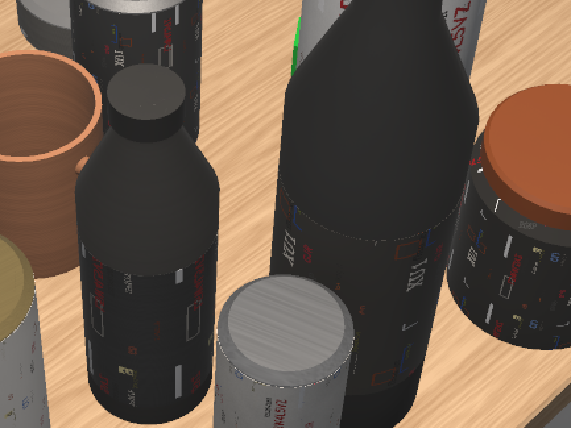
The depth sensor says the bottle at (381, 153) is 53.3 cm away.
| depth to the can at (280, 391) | 54.6 cm |
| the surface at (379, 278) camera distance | 58.2 cm |
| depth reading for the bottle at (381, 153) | 53.3 cm |
